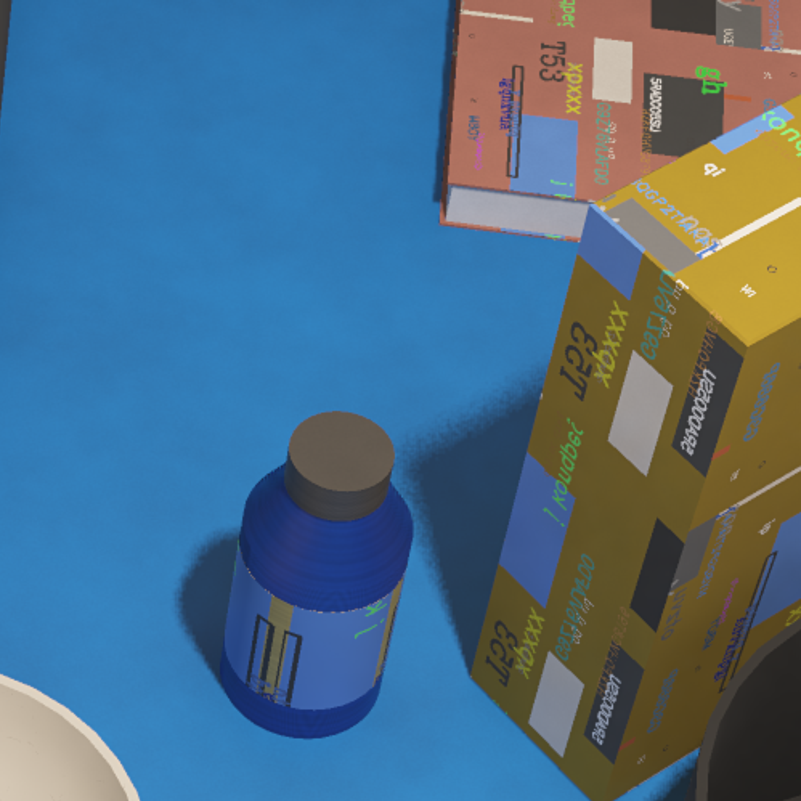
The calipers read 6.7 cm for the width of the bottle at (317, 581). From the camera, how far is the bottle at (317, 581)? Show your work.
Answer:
Actual span ~ 6.7 cm (from the question)
Edges: (236, 558), (399, 590)
Span in the image = sqrt((399 - 236)**2 + (590 - 558)**2) = 166 px
Focal length ~ 3340 px
Depth = focal length * actual span / span in the image = 3340 * 6.7 / 166 = 134.8 cm
